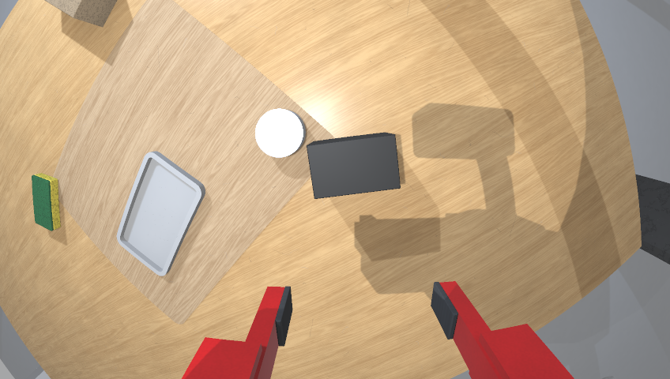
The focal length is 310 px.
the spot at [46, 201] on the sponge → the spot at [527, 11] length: 853 millimetres
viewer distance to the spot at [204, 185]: 394 millimetres
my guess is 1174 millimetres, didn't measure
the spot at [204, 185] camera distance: 394 millimetres
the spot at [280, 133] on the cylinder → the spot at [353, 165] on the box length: 105 millimetres
